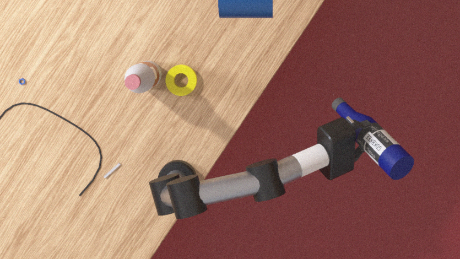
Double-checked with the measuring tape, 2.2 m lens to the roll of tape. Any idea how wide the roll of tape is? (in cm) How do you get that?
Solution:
Distance = 220.0 cm (given)
Edges: (167, 87), (195, 73)
Size in pixels = sqrt((195 - 167)^2 + (87 - 73)^2) = 31 px
Focal length ≈ 1000 px
True size = distance * size in pixels / focal length = 220.0 * 31 / 1000 = 6.8 cm
